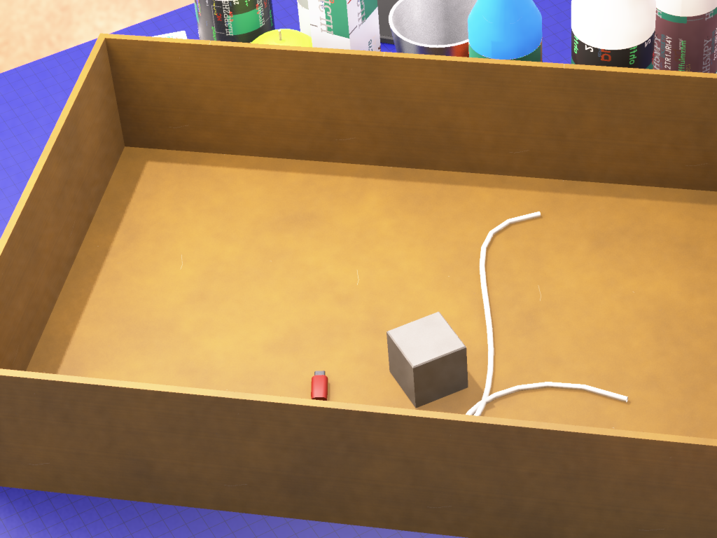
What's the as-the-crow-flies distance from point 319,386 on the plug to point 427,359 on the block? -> 0.3 ft
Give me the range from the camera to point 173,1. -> 10.3 ft
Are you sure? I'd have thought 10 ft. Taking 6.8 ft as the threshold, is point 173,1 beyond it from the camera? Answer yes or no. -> Yes
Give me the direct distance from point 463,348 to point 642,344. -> 0.5 ft
